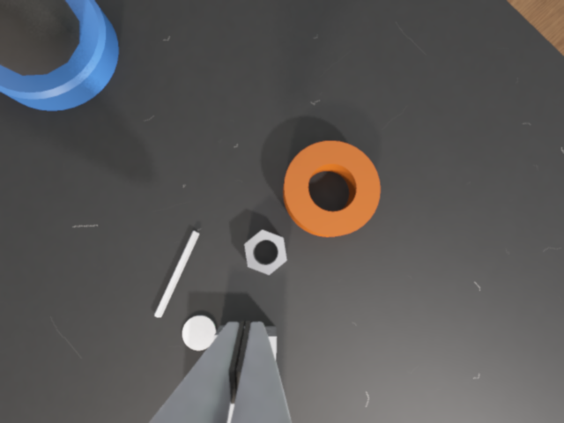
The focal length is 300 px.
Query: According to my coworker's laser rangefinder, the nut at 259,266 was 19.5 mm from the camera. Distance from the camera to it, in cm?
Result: That 19.5 mm doesn't fit this picture. I'd estimate 19.5 cm.
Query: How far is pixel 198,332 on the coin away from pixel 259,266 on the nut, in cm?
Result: 6.1 cm
